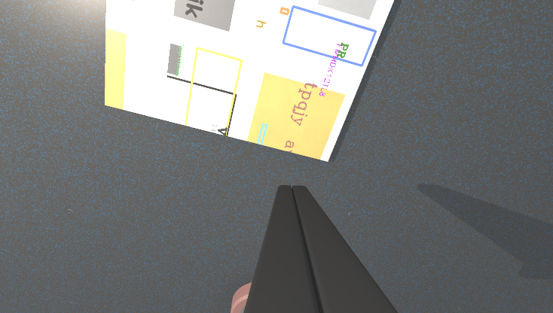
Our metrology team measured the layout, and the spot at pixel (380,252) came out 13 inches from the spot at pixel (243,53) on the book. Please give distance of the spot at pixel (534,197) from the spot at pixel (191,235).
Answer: 17.9 inches
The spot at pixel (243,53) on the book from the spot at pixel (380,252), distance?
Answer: 13 inches
